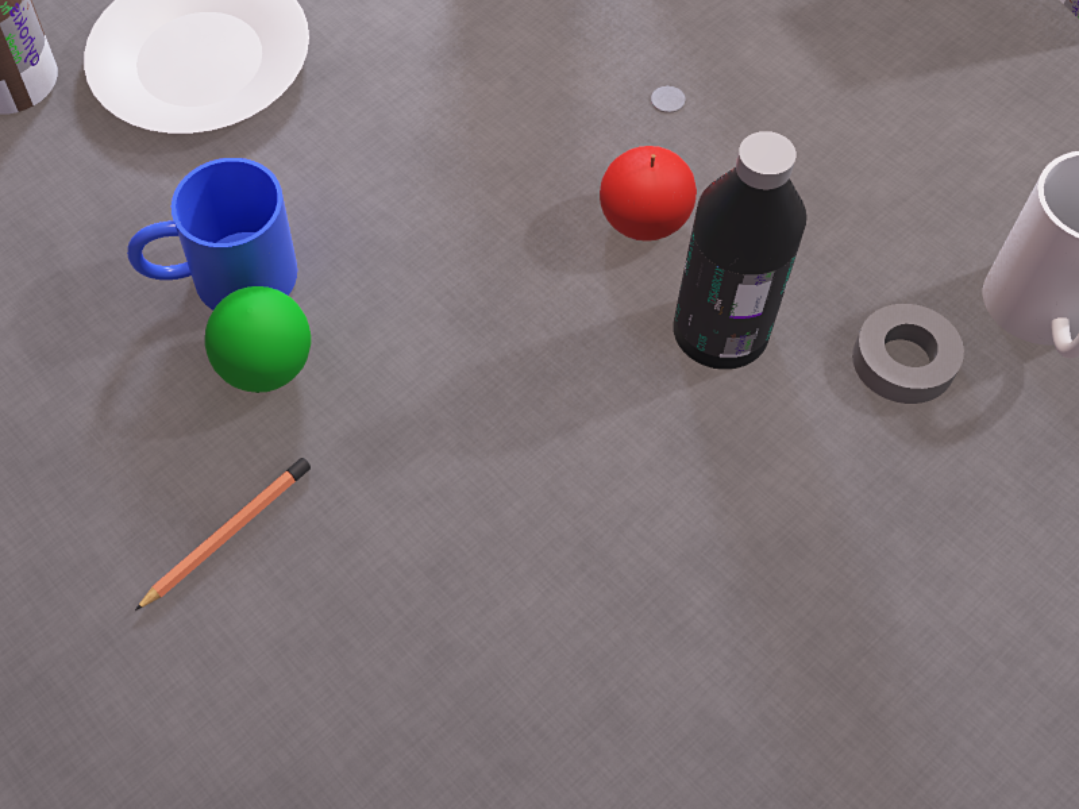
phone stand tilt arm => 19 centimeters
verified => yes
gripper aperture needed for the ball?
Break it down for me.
Depth: about 87.1 cm
Edges: (205, 339), (309, 339)
Size in the image = 309 - 205 = 104 px
Focal length: about 1390 px
Real size = depth * size in the image / focal length = 87.1 * 104 / 1390 = 6.5 cm
